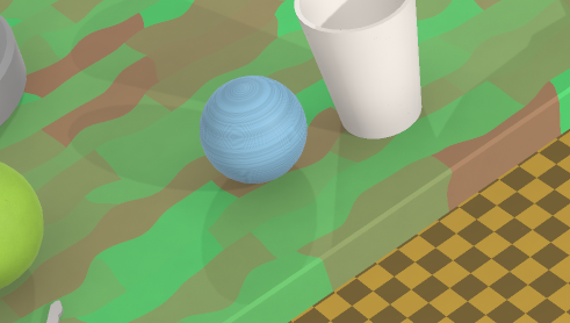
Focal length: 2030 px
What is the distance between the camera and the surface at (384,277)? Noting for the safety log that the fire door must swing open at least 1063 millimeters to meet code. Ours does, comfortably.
2431 millimeters

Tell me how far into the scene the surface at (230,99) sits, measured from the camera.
1177 millimeters

